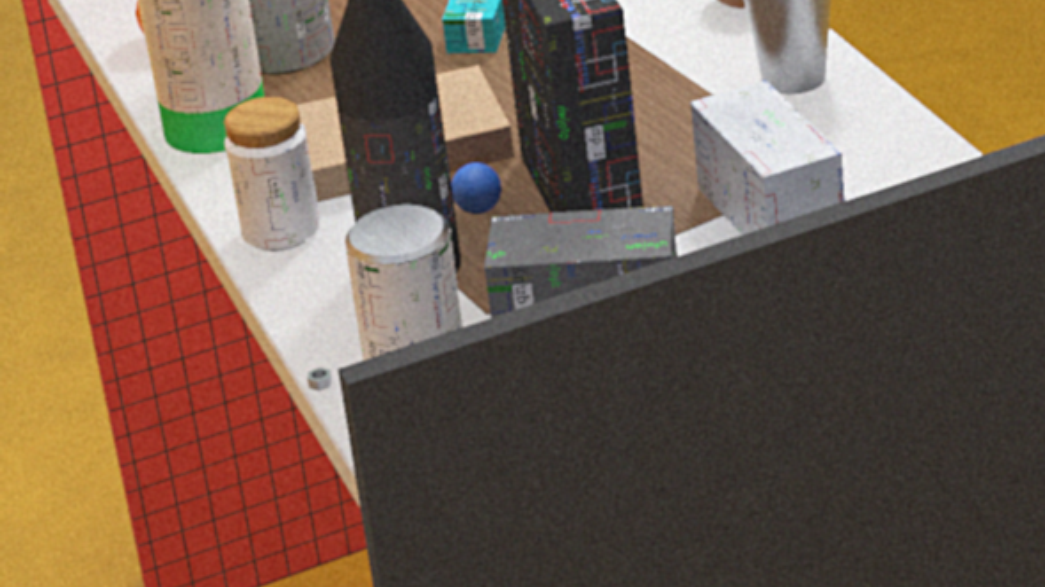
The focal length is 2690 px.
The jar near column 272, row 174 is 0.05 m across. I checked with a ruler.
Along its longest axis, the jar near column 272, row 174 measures 0.1 m.
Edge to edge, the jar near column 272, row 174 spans 0.05 m.
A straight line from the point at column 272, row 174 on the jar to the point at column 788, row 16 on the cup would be 0.37 m long.
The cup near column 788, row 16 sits 1.82 m from the camera.
